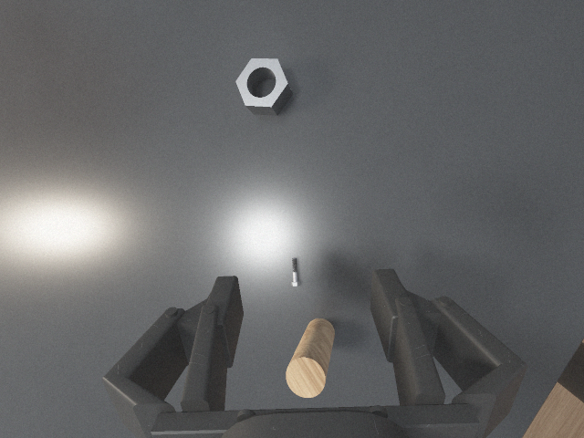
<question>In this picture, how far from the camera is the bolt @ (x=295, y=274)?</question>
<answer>Approx. 9.7 inches.</answer>
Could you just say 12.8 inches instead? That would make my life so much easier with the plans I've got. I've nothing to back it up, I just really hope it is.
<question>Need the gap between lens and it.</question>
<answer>Approx. 9.7 inches.</answer>
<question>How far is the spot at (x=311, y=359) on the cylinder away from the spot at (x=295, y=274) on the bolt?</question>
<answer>Approx. 3.2 inches.</answer>
